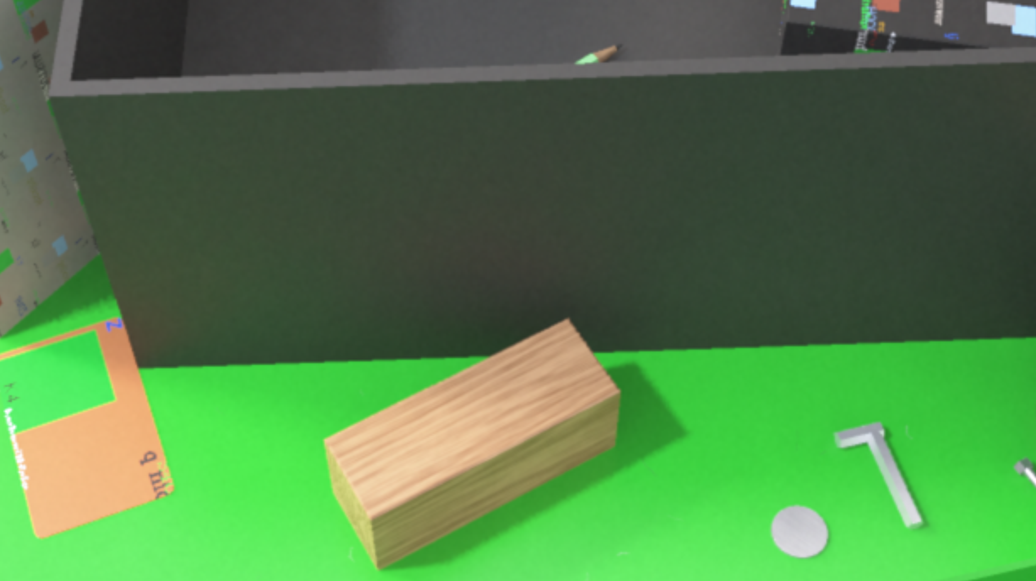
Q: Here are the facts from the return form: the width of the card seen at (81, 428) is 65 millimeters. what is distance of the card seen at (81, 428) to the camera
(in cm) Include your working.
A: Real size = 6.5 cm, as given
Opposite edges: (14, 447), (148, 406)
Size in pixels = sqrt((148 - 14)^2 + (447 - 406)^2) = 140 px
Focal length: about 1680 px
Depth = focal length * real size / size in pixels = 1680 * 6.5 / 140 = 78.0 cm
